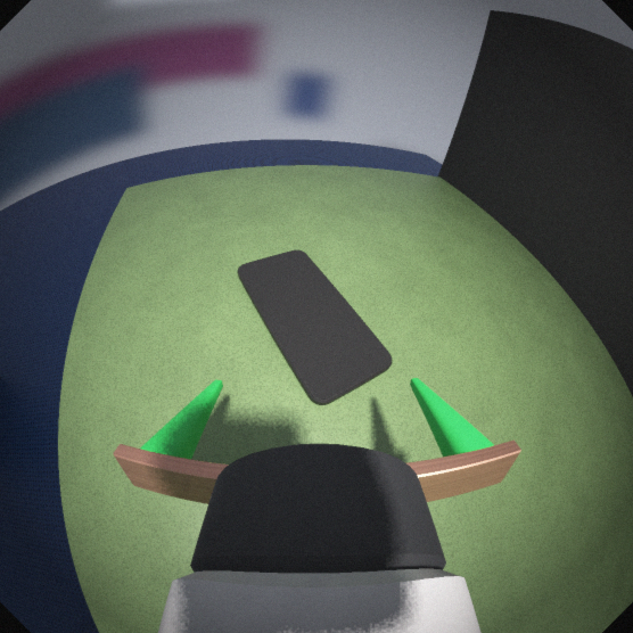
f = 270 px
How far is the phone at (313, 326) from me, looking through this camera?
approx. 21.1 centimetres
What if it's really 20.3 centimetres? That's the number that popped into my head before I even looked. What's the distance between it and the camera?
approx. 21.1 centimetres
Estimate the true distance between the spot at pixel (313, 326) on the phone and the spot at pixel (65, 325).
approx. 180.9 centimetres
